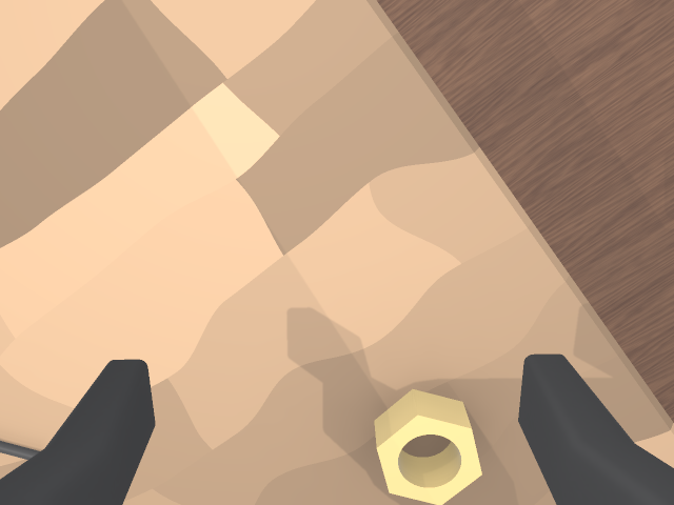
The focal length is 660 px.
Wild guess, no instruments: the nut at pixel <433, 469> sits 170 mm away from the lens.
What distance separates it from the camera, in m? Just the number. 0.189
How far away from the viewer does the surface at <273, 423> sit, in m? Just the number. 0.192
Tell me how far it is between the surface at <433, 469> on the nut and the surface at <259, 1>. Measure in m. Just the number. 0.133
